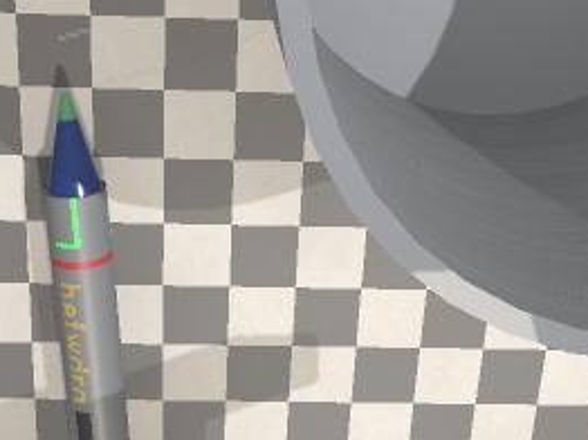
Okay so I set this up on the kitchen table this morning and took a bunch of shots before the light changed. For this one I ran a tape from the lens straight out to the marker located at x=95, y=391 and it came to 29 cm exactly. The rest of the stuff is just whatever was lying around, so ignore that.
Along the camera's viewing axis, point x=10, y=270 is 29.3 cm out.
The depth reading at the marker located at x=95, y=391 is 29 cm.
